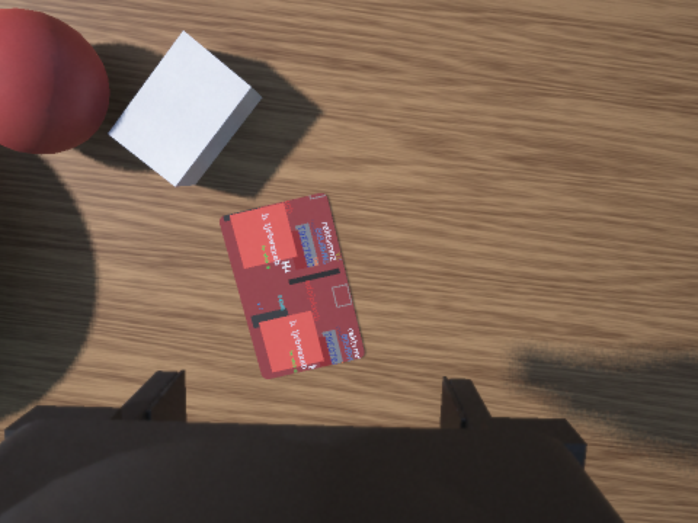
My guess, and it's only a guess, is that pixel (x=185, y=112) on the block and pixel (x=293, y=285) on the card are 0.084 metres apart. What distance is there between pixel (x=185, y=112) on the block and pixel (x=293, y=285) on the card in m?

0.094 metres

